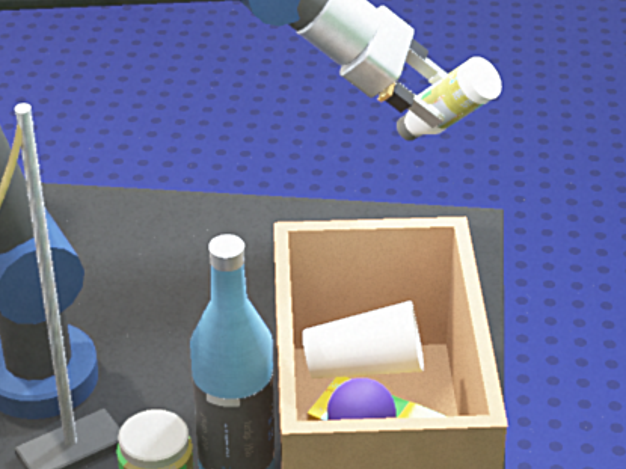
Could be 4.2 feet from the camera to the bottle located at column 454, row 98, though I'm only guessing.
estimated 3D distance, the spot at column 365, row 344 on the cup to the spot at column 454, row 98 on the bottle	1.1 feet
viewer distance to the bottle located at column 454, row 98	5.4 feet
